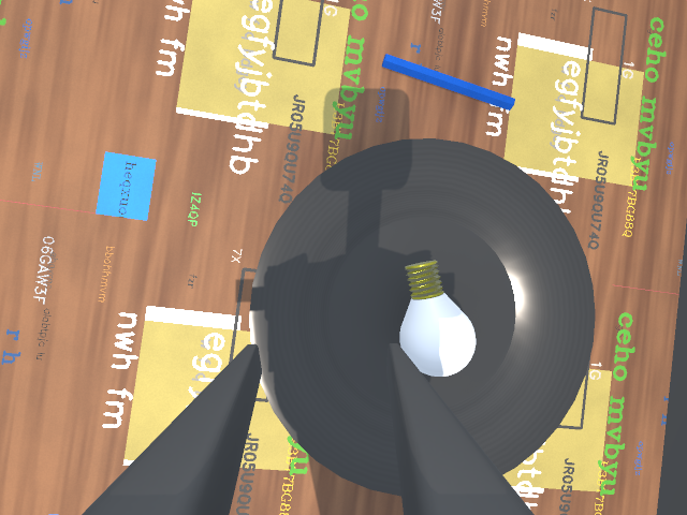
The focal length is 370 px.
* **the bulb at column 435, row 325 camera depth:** 17.1 centimeters
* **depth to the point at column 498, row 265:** 21.1 centimeters
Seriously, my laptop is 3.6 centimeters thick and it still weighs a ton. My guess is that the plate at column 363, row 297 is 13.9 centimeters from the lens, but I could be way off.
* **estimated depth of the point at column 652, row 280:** 22.7 centimeters
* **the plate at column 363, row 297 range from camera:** 20.2 centimeters
